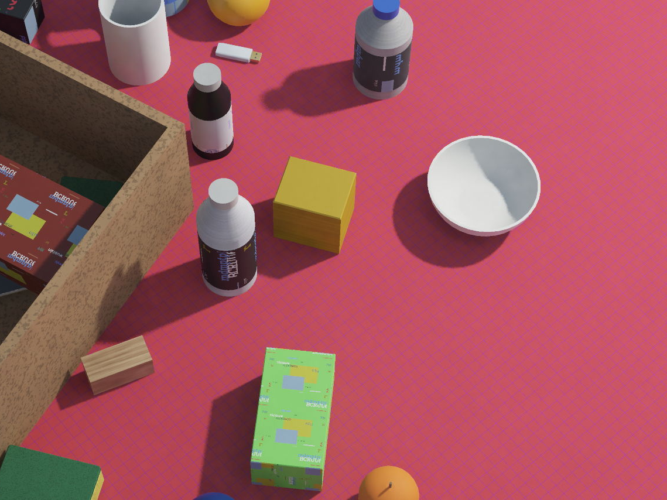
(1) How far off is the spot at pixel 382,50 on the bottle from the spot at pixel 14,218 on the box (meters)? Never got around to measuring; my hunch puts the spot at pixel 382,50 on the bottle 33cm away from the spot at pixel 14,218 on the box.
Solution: Roughly 0.45 m.
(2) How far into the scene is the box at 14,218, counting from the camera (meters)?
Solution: The camera is 1.58 m from the box at 14,218.
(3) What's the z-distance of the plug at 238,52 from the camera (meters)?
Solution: It's roughly 1.82 m from the lens.
